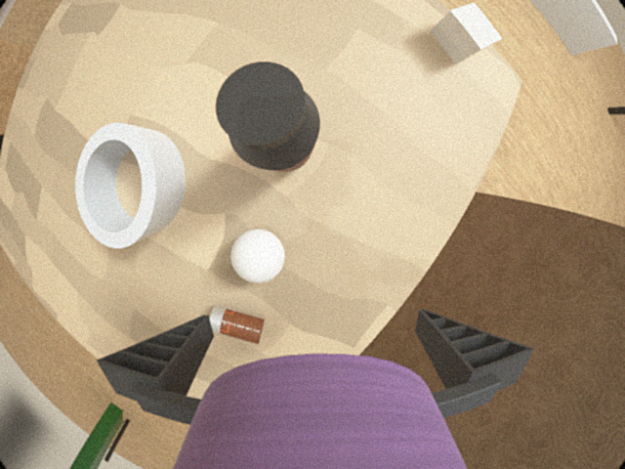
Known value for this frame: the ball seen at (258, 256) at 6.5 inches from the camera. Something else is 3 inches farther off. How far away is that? 9.5 inches
